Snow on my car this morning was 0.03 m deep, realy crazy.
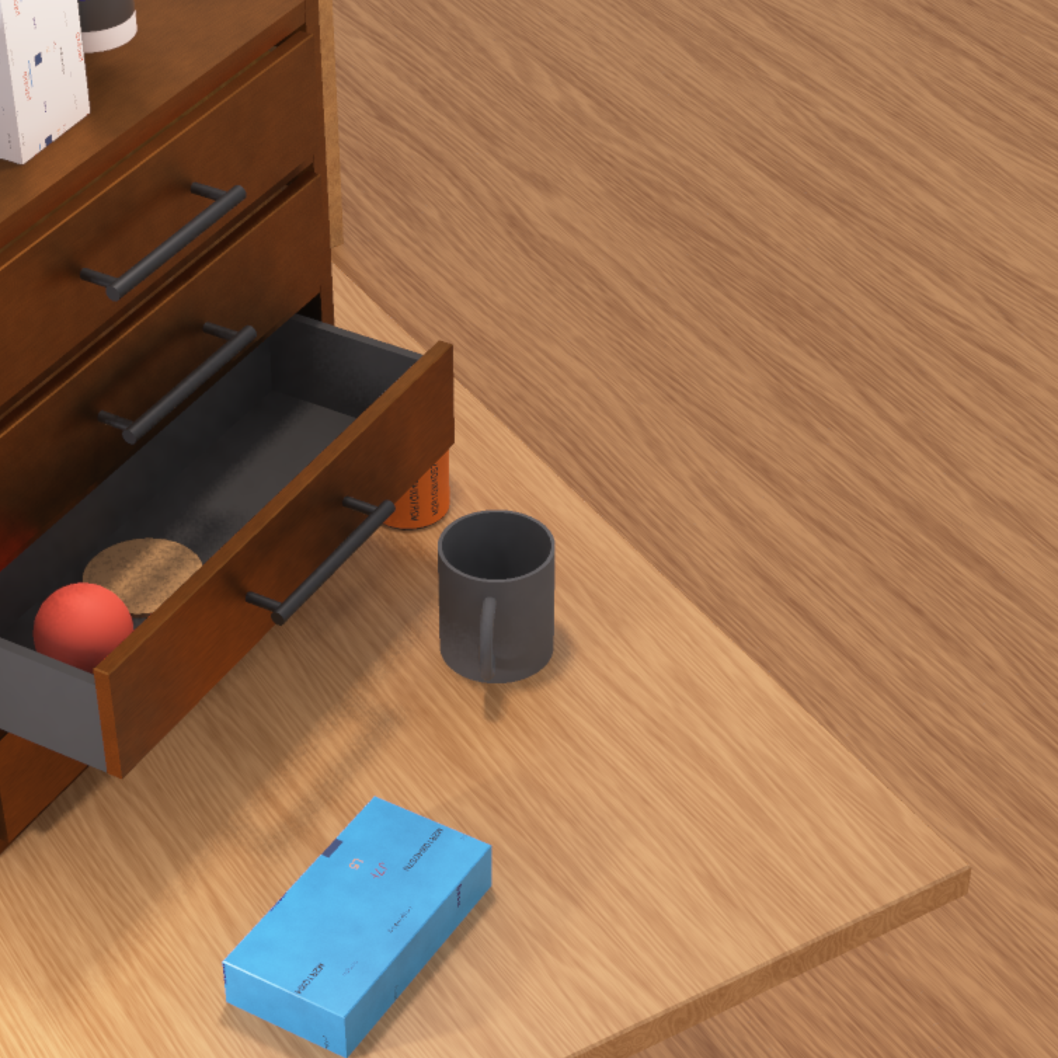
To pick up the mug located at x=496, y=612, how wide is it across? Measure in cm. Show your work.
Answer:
Depth ≈ 192.4 cm
Edge pixels: (439, 596), (553, 596)
Span in pixels = 553 - 439 = 114 px
Focal length ≈ 2600 px
Physical span = depth * span in pixels / focal length = 192.4 * 114 / 2600 = 8.4 cm
